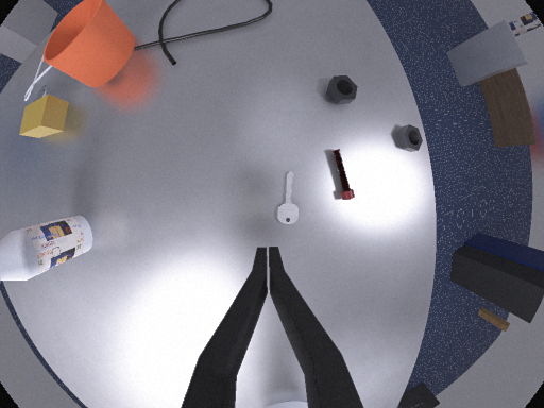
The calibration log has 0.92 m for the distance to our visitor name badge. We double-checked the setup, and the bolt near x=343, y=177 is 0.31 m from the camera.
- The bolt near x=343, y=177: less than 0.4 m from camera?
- Yes
